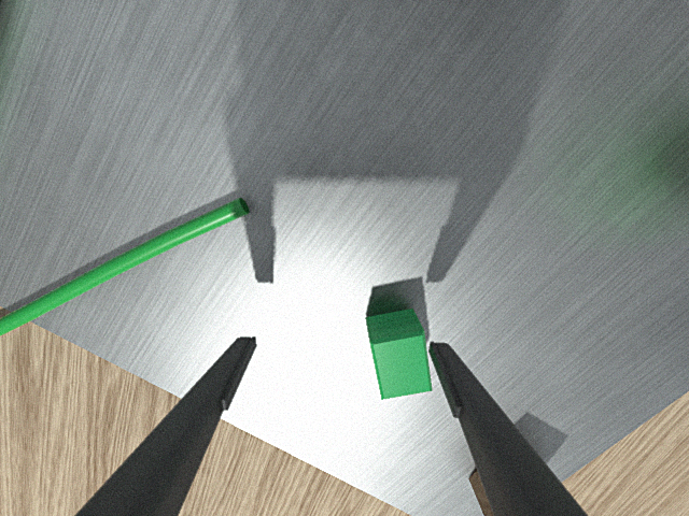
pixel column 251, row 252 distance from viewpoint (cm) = 11.2
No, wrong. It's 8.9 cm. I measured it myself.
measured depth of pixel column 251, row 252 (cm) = 8.9
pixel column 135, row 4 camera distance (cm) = 6.9
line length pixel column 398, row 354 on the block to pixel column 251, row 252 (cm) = 5.6
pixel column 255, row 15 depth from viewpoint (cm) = 7
